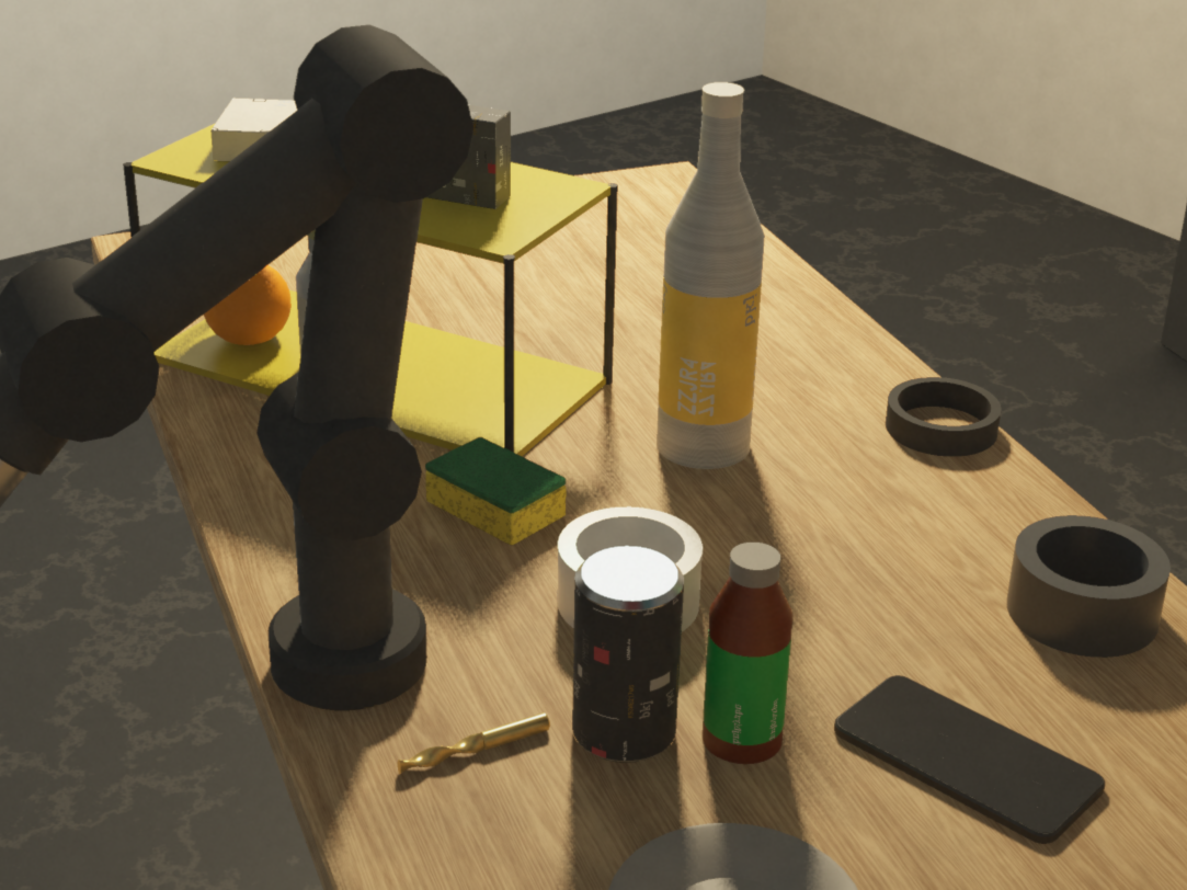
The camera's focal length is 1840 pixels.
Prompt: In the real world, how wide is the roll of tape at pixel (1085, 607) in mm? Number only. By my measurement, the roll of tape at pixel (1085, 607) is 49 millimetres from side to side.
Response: 49

